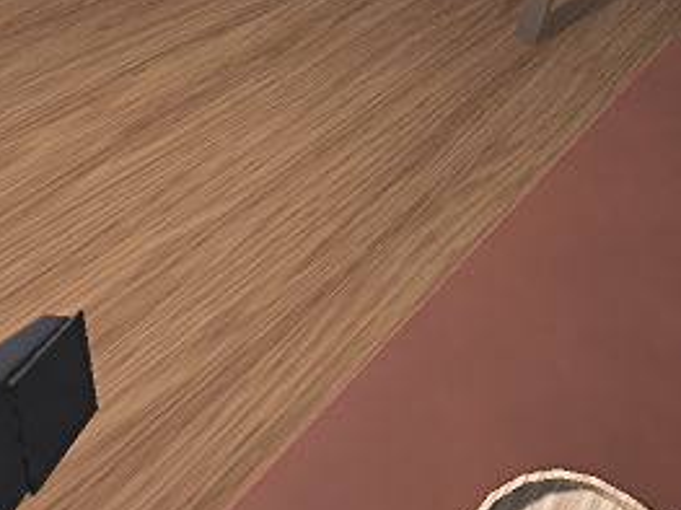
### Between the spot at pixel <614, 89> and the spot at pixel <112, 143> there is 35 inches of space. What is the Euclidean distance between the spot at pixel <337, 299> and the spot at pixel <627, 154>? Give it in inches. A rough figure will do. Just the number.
24

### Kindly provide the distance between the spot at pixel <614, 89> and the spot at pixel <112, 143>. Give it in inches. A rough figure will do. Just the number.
35

